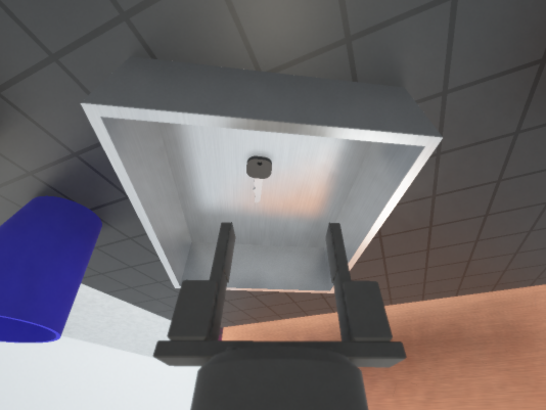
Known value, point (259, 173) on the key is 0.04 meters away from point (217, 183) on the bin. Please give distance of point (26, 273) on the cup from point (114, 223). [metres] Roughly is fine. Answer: 0.08 meters
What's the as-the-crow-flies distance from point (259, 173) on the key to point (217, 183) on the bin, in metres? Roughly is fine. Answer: 0.04 meters
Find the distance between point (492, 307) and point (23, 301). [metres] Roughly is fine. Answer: 0.7 meters
